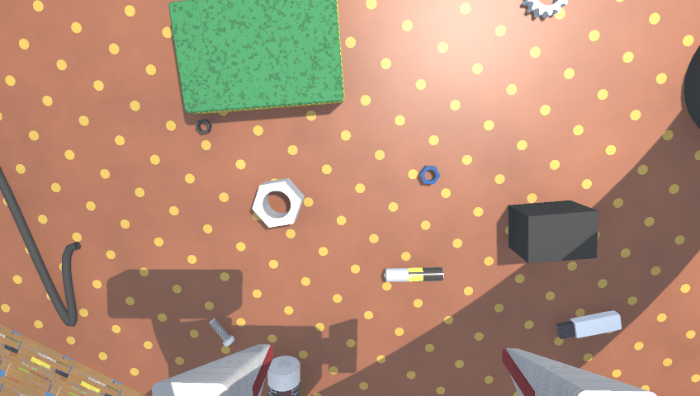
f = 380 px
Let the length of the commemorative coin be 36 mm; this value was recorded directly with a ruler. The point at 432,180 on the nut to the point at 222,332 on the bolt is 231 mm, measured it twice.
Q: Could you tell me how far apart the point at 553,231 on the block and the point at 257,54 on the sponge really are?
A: roughly 256 mm
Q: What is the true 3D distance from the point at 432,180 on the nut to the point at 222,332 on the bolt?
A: 231 mm
